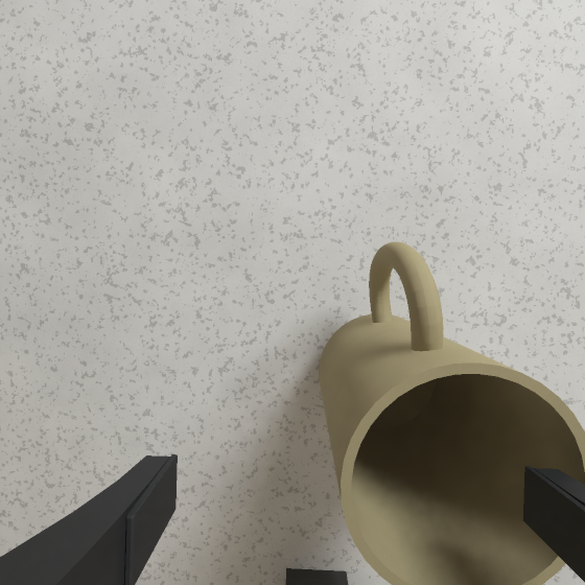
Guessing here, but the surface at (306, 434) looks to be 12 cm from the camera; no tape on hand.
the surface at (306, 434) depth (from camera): 22 cm
